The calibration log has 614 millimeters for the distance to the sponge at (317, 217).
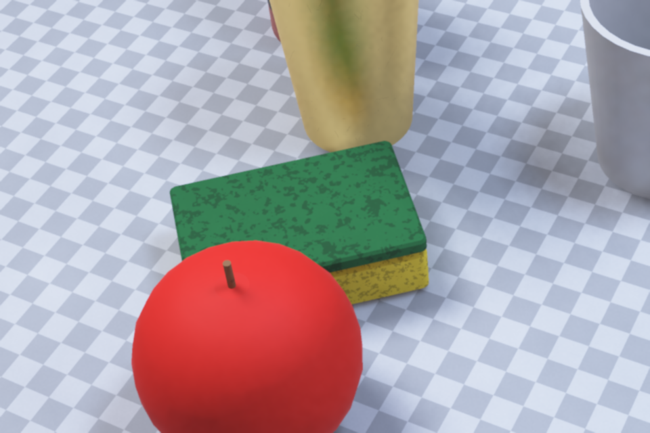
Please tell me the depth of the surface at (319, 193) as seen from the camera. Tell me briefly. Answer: It's 625 millimeters away.
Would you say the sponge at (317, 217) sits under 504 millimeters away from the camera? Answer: no
